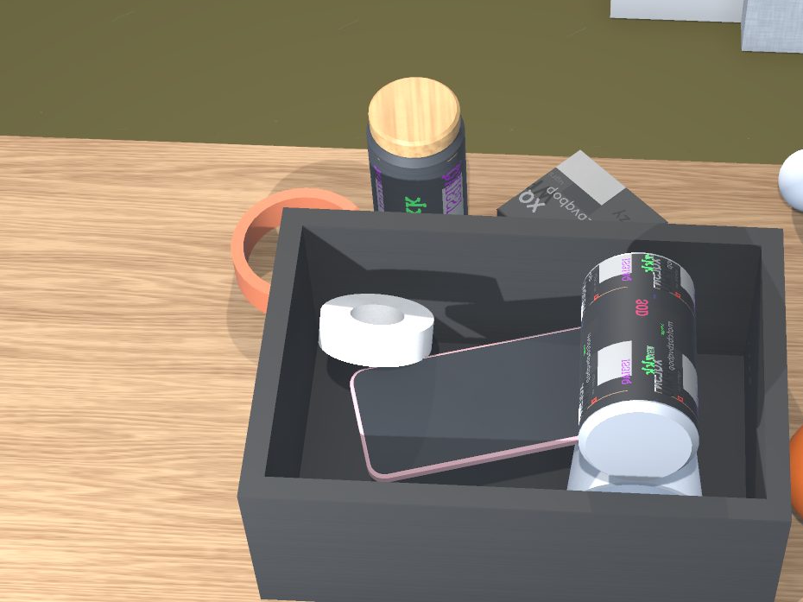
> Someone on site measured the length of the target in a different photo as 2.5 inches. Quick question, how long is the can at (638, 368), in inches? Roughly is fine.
roughly 5 inches
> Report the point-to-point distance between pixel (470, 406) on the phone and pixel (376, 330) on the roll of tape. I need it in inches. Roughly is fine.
roughly 3 inches
